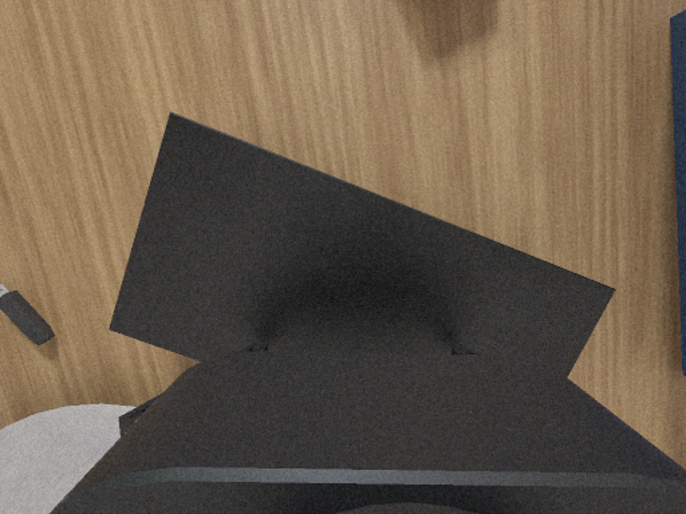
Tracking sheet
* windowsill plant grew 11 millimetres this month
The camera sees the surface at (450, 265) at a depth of 153 millimetres.
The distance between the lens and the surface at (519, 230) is 206 millimetres.
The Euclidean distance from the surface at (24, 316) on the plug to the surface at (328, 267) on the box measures 201 millimetres.
